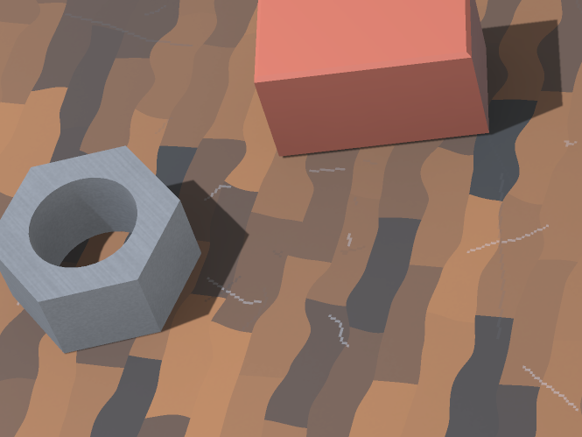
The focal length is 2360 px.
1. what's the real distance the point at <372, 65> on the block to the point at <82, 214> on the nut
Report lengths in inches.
roughly 3 inches
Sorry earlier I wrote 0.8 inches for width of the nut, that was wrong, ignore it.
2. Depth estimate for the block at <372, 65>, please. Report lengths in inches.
roughly 20.8 inches
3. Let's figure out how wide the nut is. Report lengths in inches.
roughly 1.7 inches
